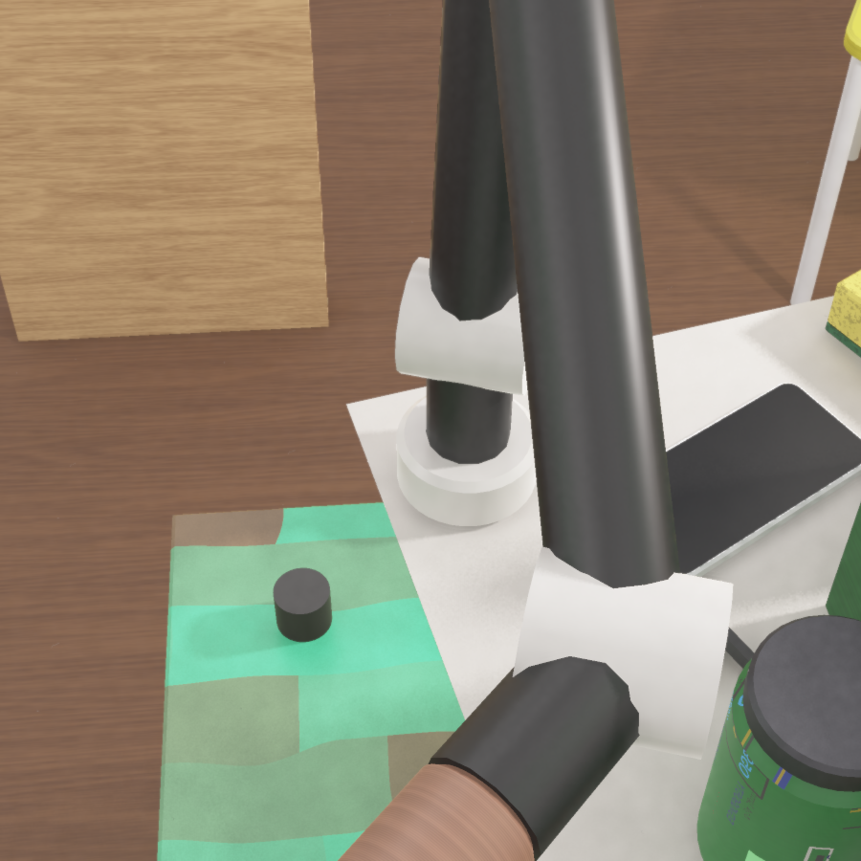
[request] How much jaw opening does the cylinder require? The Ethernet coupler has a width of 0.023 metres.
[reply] 0.026 metres.
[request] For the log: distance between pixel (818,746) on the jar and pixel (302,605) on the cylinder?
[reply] 0.267 metres.
